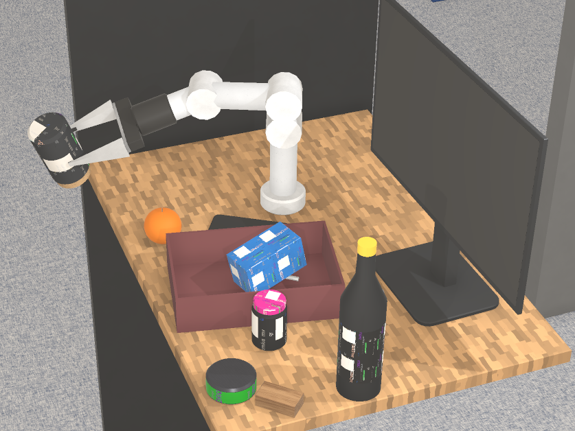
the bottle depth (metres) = 2.16
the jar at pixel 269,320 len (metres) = 0.11
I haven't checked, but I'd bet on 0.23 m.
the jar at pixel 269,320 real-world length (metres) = 0.11
